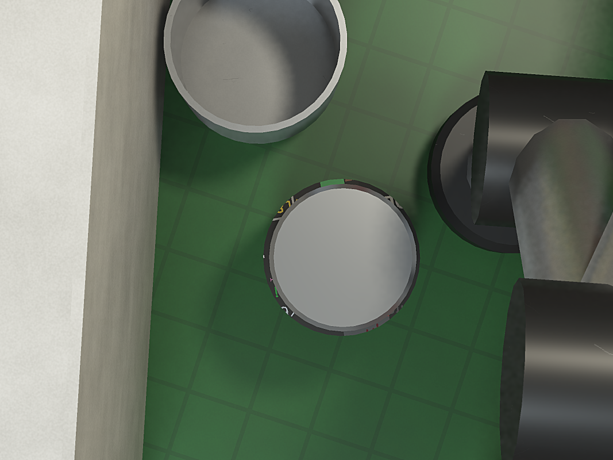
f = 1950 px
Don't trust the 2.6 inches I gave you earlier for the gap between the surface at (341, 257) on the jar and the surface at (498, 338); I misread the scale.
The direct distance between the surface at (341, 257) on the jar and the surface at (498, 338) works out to 5.5 inches.
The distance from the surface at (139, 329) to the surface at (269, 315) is 3.7 inches.
